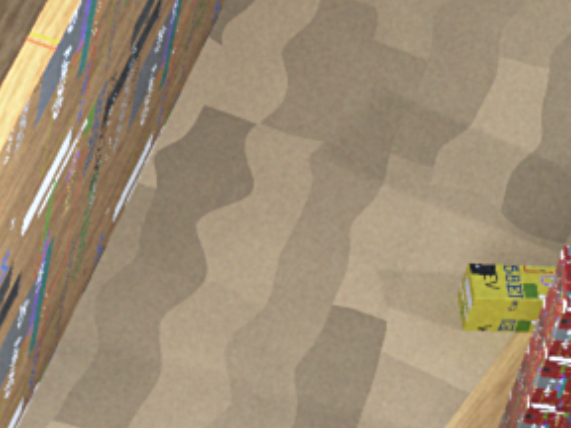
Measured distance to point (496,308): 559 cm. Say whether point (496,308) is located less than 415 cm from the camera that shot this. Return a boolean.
False
